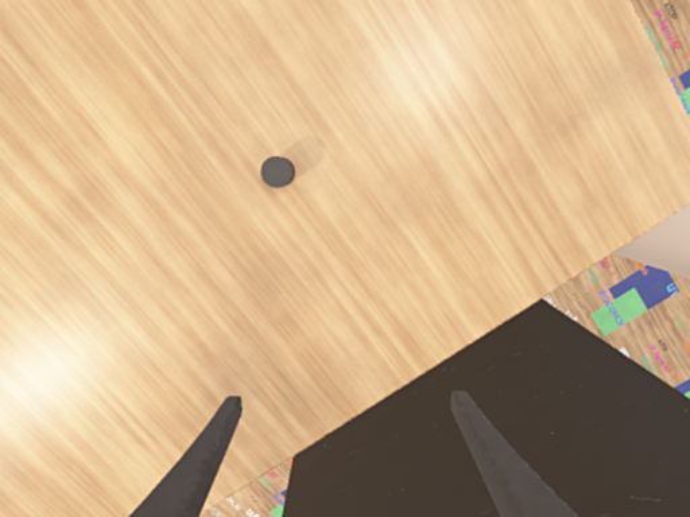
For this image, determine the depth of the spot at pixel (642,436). 481 millimeters
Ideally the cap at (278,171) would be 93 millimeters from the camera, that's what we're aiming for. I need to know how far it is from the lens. 205 millimeters
